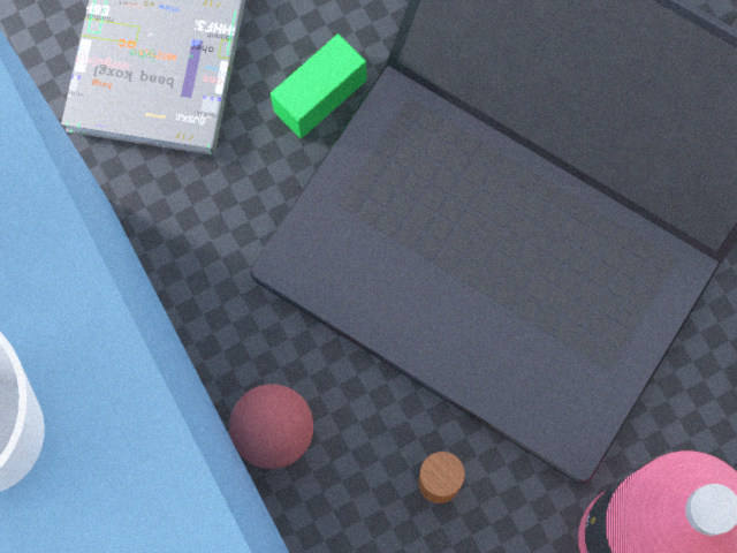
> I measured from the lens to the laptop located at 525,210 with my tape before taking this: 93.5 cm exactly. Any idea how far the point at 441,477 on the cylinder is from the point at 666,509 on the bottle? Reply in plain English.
Straight line: 18.3 cm.
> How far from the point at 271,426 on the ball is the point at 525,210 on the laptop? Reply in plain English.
It comes to 20.7 cm.
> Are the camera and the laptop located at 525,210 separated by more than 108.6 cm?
No
